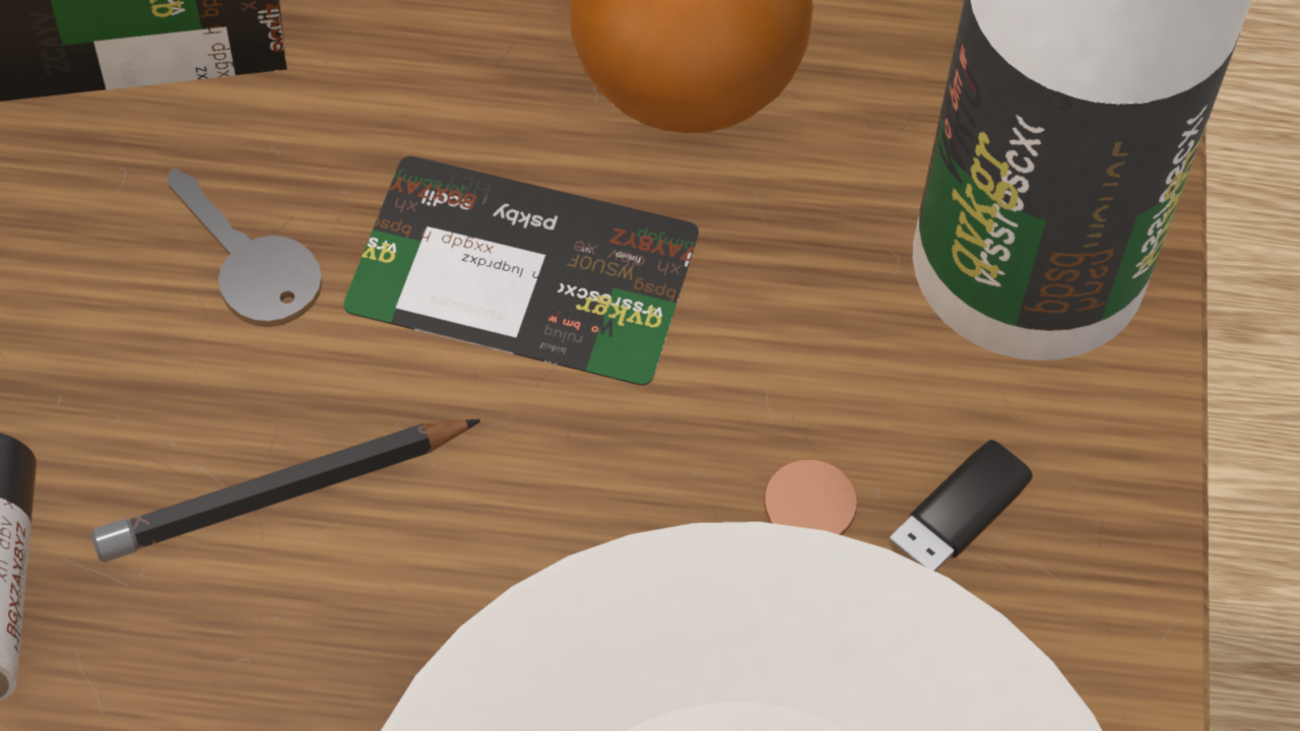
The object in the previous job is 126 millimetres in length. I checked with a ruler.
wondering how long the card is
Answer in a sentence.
I'd put the card at 86 millimetres.
